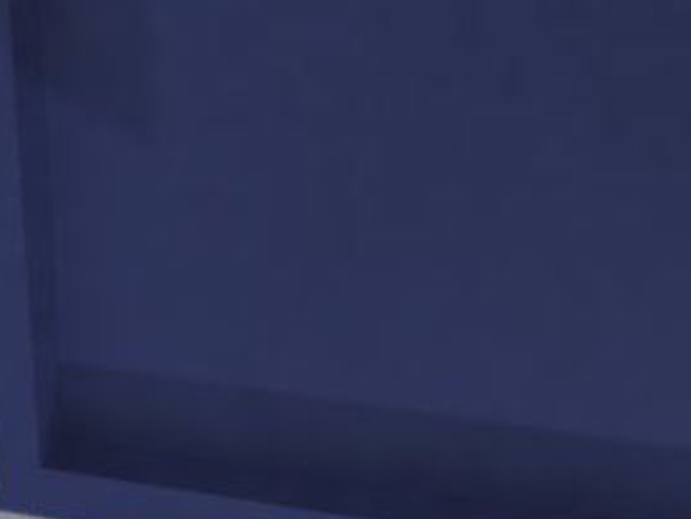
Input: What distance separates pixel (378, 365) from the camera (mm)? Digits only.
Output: 143
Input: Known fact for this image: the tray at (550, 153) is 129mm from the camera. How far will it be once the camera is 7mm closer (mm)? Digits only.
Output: 122
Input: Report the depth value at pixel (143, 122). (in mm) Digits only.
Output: 137
